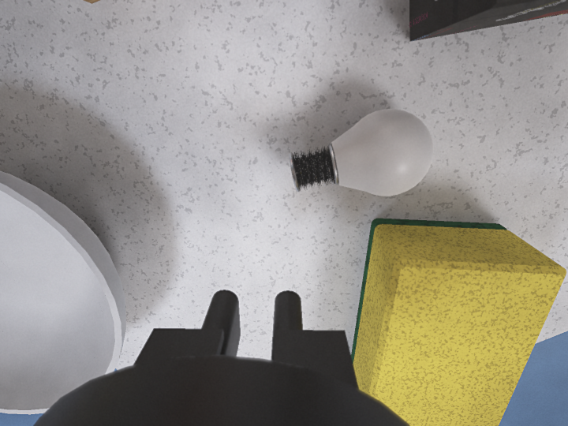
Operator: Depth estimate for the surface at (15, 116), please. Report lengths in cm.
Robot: Around 13.7 cm.
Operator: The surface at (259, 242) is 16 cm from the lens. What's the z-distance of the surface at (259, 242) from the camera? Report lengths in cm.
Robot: 16 cm.
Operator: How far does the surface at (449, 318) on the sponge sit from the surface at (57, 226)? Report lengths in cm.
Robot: Around 15.6 cm.
